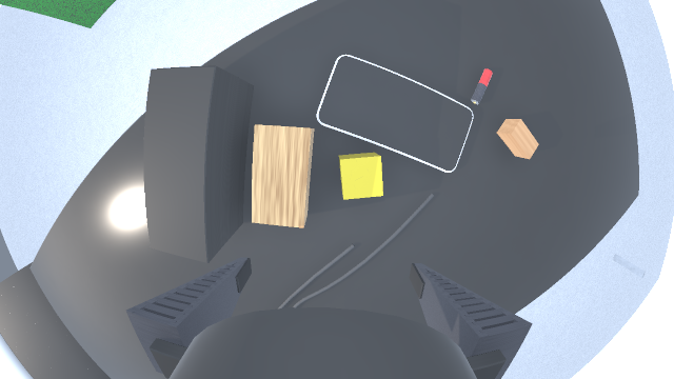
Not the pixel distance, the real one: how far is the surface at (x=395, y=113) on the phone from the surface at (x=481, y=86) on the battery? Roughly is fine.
4 inches
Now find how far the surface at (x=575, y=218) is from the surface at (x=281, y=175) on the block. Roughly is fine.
18 inches
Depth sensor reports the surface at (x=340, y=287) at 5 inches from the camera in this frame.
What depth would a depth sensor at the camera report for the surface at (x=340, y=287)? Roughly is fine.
5 inches
